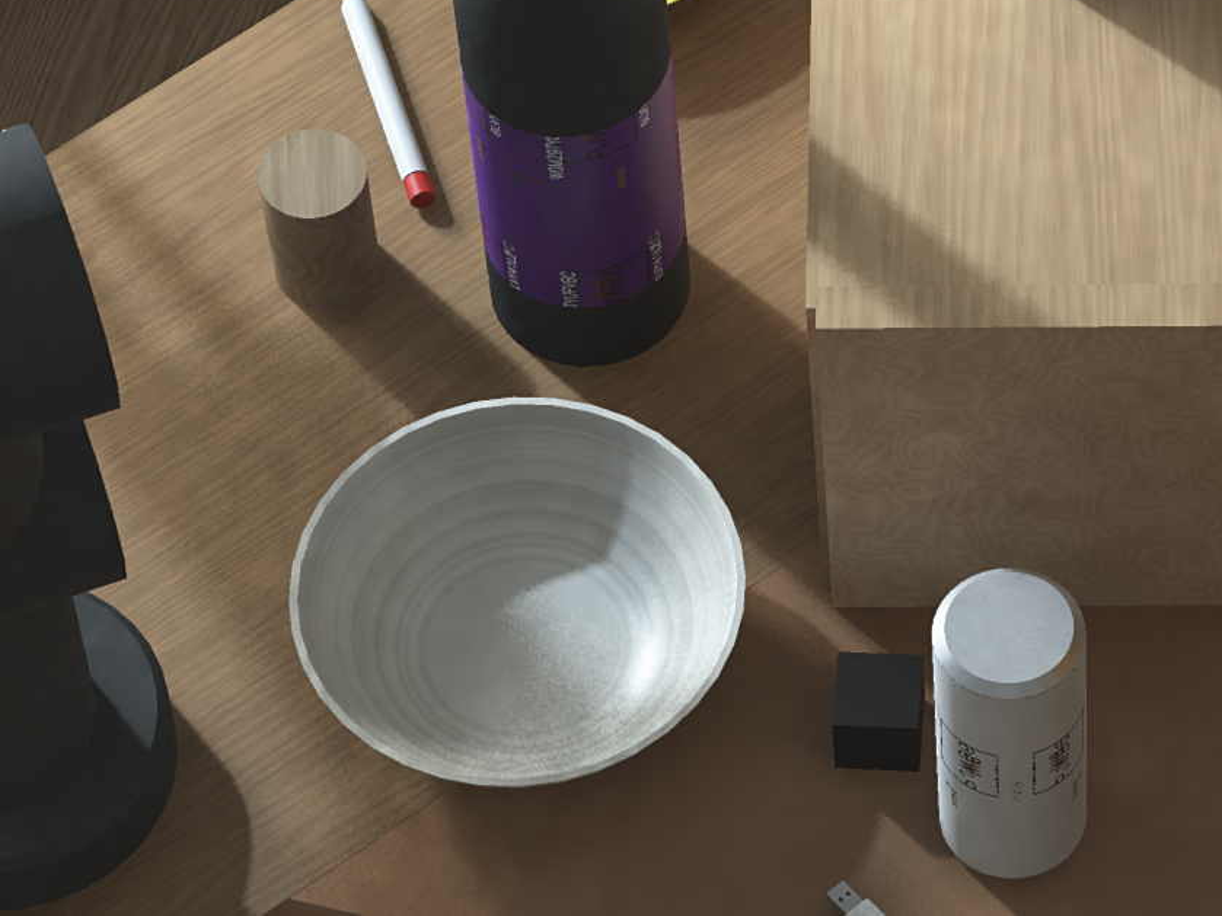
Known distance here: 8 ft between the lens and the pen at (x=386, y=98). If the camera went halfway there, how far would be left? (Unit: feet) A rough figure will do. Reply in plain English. That comes to 4 ft.
